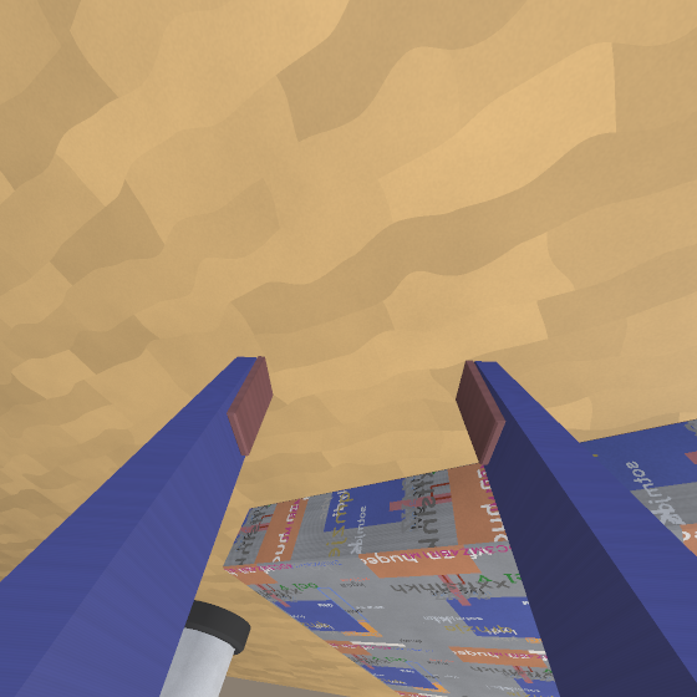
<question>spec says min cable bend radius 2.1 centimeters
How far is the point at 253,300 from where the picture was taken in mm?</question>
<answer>101</answer>
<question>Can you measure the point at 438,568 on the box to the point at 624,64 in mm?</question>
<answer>155</answer>
